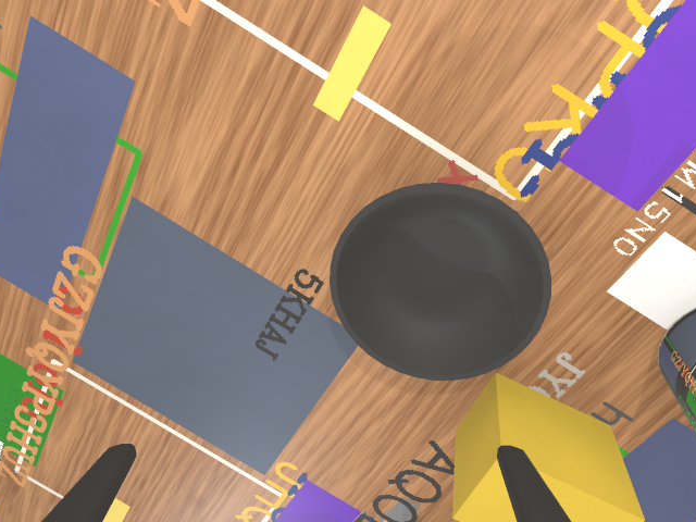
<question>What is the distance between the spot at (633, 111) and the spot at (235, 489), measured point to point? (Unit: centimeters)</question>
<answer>About 29.8 centimeters apart.</answer>
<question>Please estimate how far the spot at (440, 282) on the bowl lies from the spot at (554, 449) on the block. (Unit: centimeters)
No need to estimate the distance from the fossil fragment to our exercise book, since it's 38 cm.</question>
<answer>Roughly 8.5 centimeters.</answer>
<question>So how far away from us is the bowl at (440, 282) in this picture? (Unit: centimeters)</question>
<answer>That's 22.7 centimeters.</answer>
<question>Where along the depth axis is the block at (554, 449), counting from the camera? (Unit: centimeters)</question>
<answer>It's roughly 21 centimeters from the lens.</answer>
